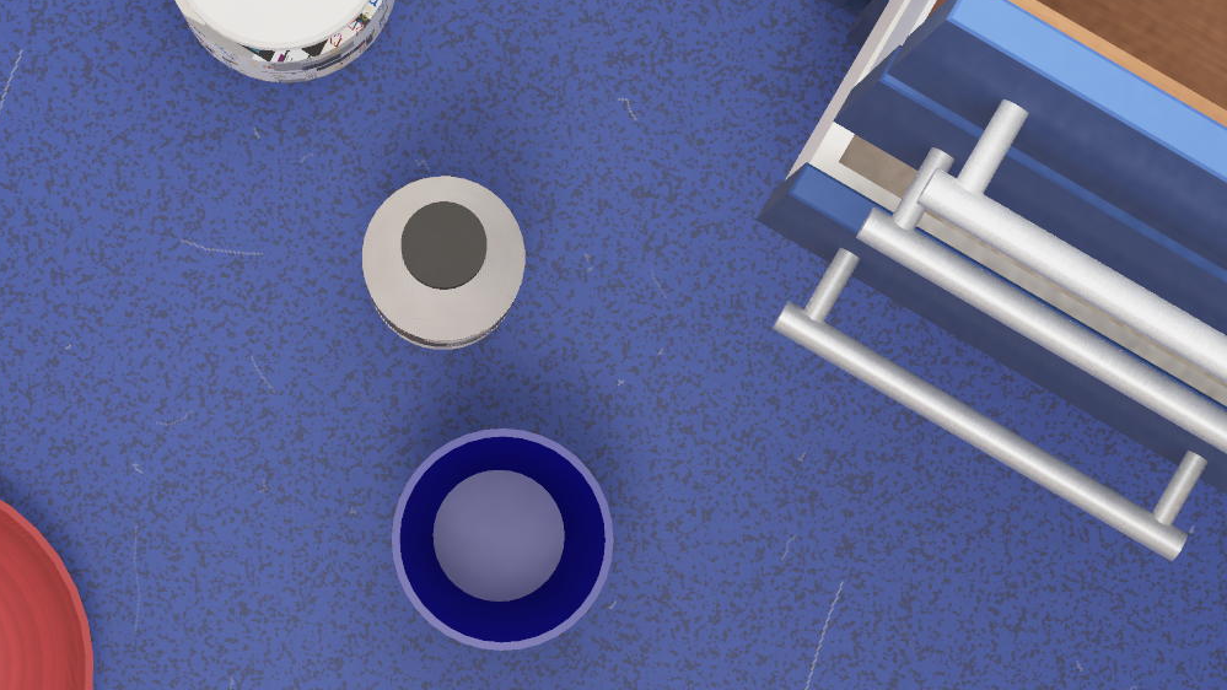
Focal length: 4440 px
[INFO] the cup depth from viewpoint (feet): 5.8
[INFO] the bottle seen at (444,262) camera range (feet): 5
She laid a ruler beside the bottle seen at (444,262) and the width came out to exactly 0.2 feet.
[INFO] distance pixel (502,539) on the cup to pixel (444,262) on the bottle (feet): 0.8
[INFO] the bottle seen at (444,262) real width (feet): 0.2
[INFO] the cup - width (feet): 0.3
